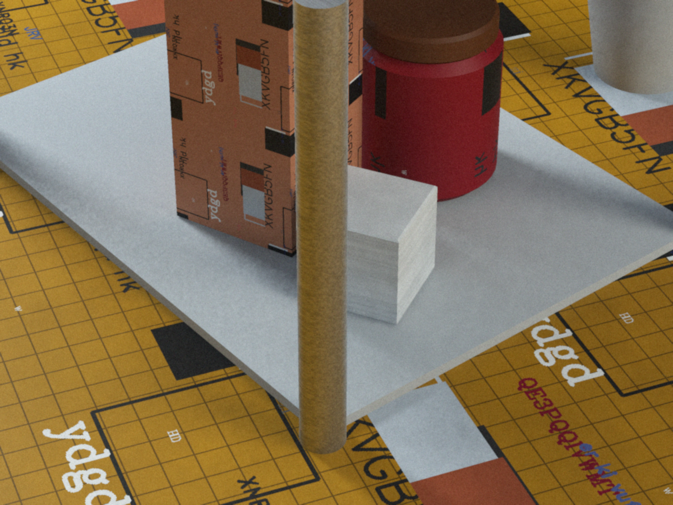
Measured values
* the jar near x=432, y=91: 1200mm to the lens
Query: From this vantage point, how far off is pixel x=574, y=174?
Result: 1287mm.
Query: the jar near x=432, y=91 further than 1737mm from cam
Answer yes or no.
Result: No.
